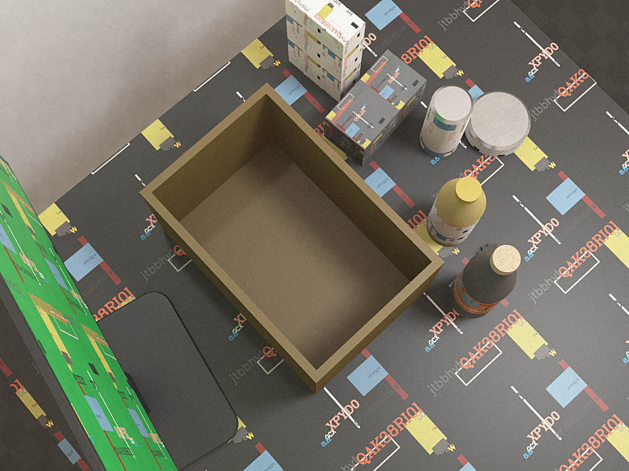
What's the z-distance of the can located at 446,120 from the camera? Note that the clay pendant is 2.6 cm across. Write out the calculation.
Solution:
True size ≈ 5.1 cm
Opposite edges: (426, 113), (465, 128)
Size in the image = √((465 − 426)² + (128 − 113)²) = 42 px
Focal length ≈ 940 px
Distance from the camera = focal length × true size / size in the image = 940 × 5.1 / 42 = 114.1 cm
